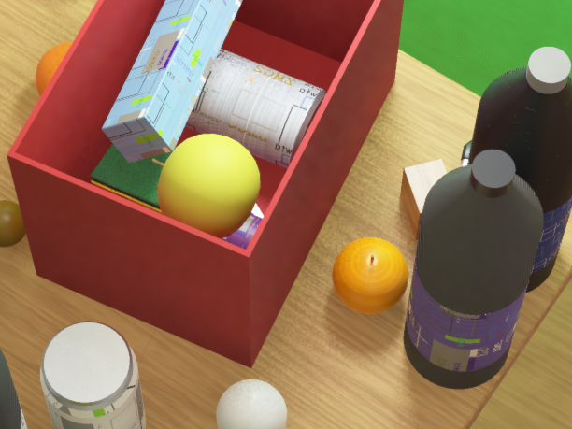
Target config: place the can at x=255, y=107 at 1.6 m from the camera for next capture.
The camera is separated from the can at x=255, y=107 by 1.7 m.
